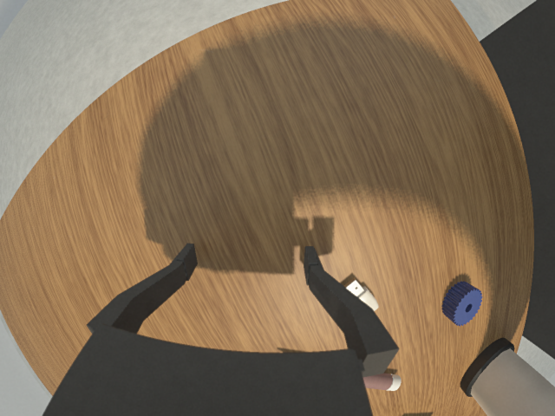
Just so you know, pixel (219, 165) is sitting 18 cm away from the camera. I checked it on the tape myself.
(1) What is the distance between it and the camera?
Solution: 18 cm
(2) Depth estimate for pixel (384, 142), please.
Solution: Approximately 17.2 cm
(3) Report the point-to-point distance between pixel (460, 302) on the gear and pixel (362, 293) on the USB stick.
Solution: Approximately 11 cm
